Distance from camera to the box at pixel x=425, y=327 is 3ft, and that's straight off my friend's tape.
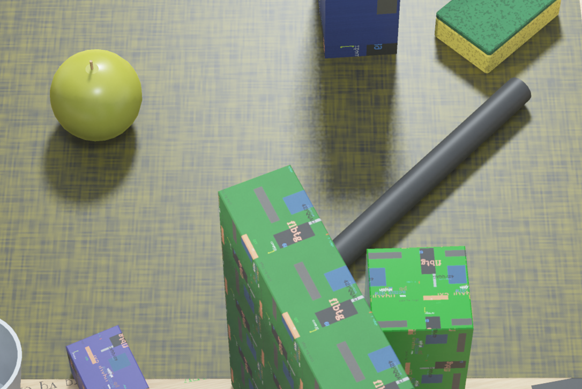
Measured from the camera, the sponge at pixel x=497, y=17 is 3.9ft away.
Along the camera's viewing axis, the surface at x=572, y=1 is 4ft out.
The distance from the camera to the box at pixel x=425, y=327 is 3ft.
